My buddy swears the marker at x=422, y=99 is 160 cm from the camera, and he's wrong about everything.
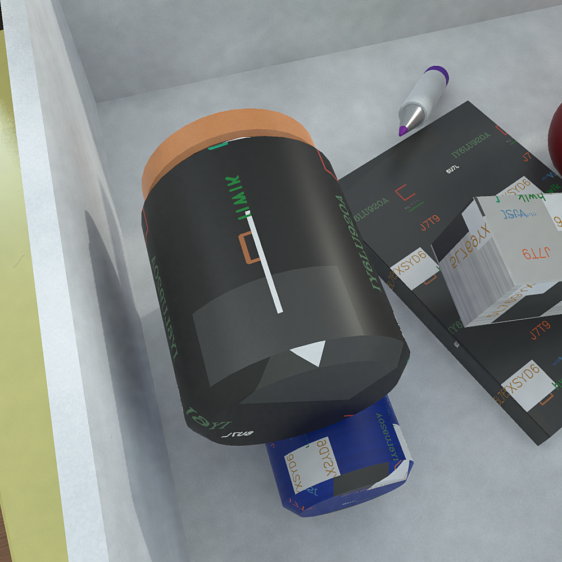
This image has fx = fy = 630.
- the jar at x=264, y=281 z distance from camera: 20 cm
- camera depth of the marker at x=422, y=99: 39 cm
